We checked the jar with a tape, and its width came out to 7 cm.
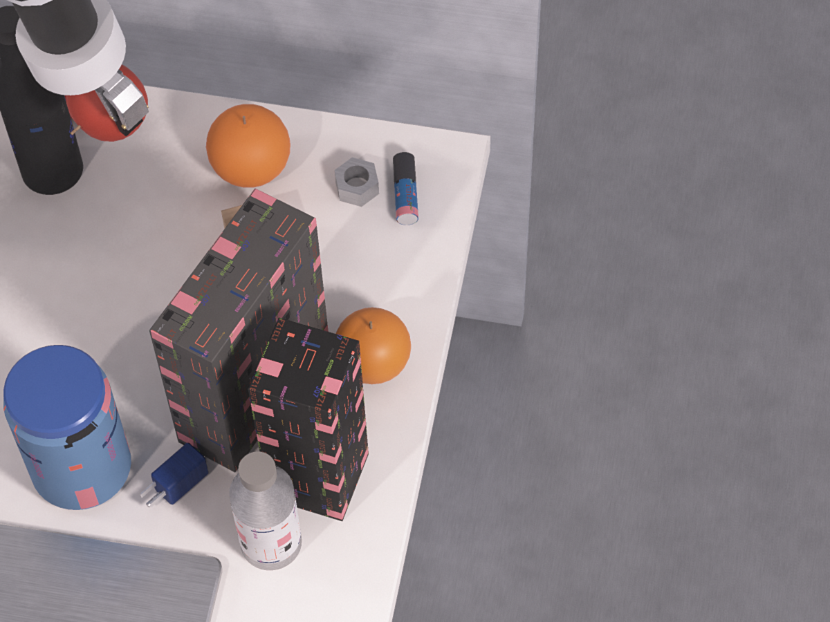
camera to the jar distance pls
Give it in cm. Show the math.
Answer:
Physical size ~ 7.0 cm (as stated)
Edges: (18, 447), (116, 407)
Size in the image = sqrt((116 - 18)**2 + (447 - 407)**2) = 106 px
Focal length ~ 2070 px
Distance = focal length * physical size / size in the image = 2070 * 7.0 / 106 = 136.7 cm
